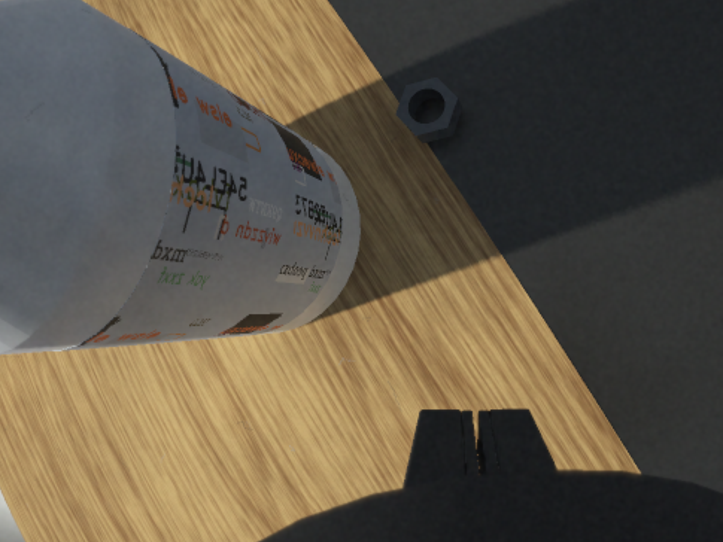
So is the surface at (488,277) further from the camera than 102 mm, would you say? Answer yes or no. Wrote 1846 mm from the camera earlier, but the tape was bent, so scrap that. Yes
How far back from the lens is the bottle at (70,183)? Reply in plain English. Close to 72 mm.
